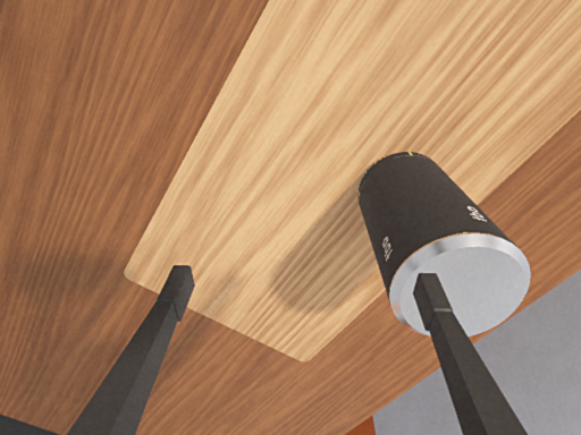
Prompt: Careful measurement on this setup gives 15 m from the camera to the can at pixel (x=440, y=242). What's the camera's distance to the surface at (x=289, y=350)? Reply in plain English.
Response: It's 36.6 cm away.

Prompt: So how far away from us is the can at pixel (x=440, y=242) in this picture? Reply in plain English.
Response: It looks closer to 15.2 cm, so I'd double-check that 15 m.

